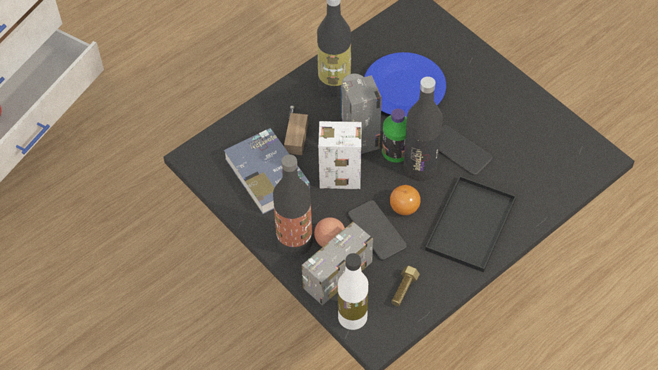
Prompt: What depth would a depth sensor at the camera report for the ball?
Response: Close to 2.48 meters.

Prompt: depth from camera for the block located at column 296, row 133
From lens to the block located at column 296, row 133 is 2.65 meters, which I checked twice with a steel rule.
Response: You said it's 2.65 meters.

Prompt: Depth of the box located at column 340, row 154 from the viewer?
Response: 2.5 meters from the camera.

